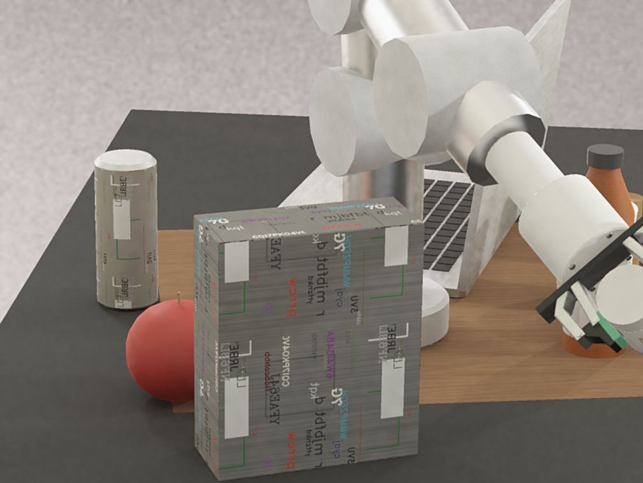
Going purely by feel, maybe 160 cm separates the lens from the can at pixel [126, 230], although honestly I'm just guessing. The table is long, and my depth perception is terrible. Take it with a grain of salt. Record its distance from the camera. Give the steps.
Physical size ≈ 14.0 cm
Edges: (125, 149), (127, 311)
Size in pixels = √((127 - 125)² + (311 - 149)²) = 162 px
Focal length ≈ 2240 px
Distance from the camera = focal length · physical size / size in pixels = 2240 · 14.0 / 162 = 193.6 cm
